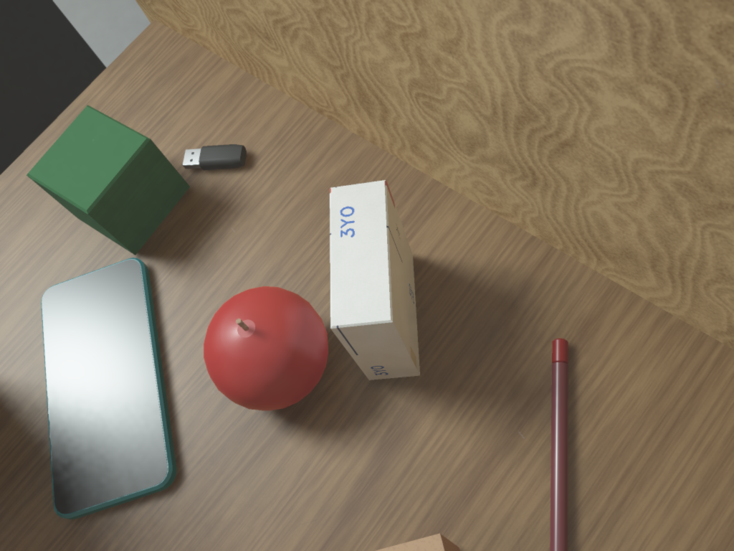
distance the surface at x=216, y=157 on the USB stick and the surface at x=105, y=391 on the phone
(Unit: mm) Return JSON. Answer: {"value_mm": 155}
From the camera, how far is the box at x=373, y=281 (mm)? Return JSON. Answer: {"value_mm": 309}
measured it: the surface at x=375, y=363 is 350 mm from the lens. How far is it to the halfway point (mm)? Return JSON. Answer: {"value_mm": 175}
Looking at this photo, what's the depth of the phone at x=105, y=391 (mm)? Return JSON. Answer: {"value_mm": 397}
